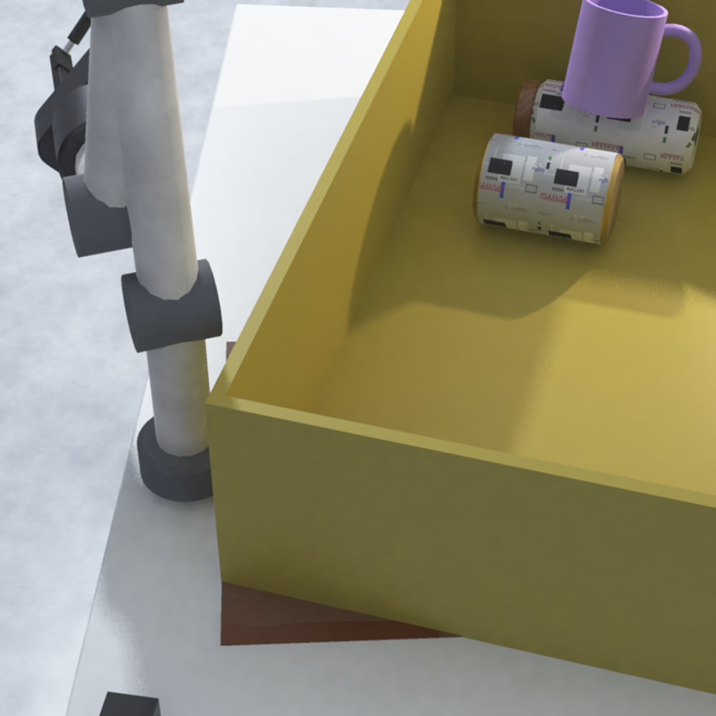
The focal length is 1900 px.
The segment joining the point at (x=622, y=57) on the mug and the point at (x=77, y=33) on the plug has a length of 43cm.
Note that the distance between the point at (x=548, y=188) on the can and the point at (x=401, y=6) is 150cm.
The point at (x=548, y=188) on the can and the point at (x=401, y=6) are 150cm apart.
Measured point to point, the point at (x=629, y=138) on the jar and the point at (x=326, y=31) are 35cm apart.
